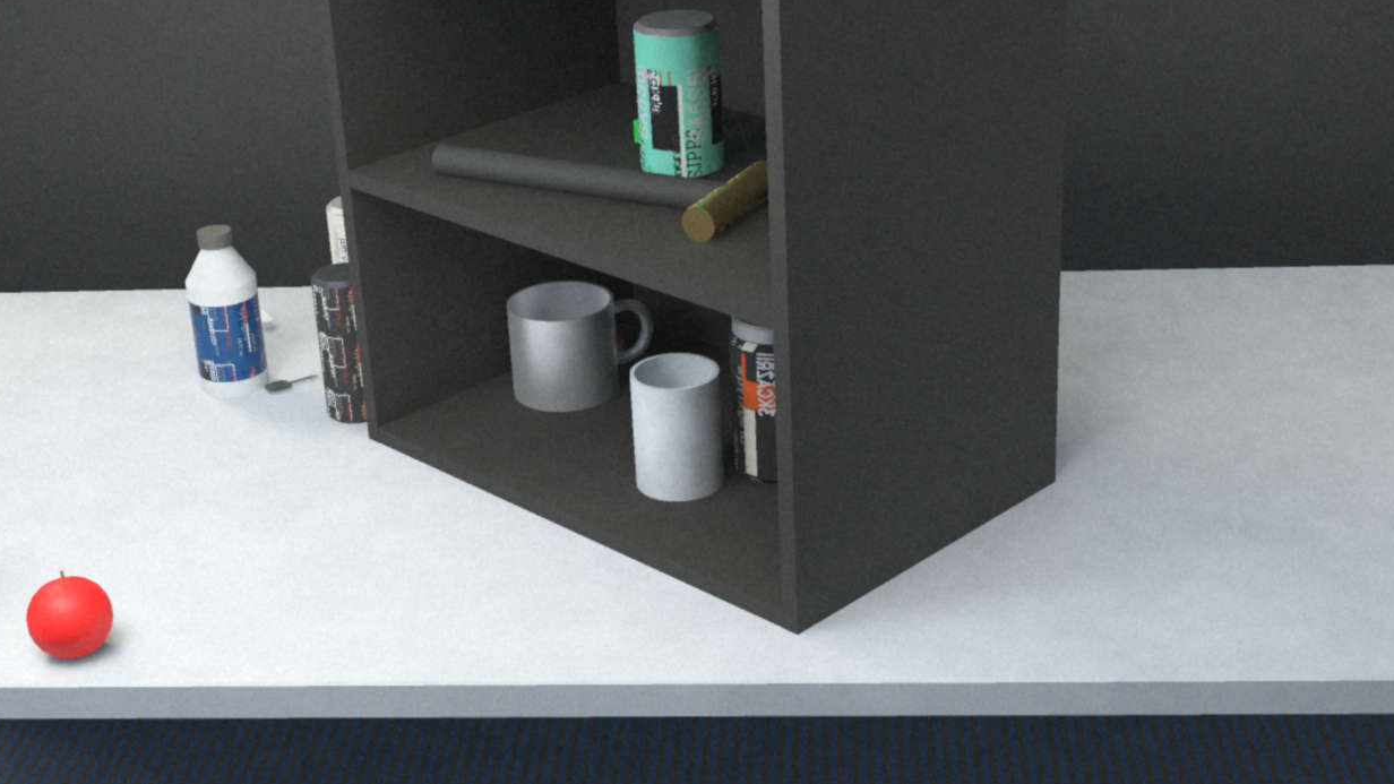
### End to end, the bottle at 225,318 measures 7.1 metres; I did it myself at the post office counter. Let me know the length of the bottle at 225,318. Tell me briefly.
It looks closer to 0.16 metres, so I'd double-check that 7.1 metres.

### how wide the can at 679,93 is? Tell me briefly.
Roughly 0.06 metres.

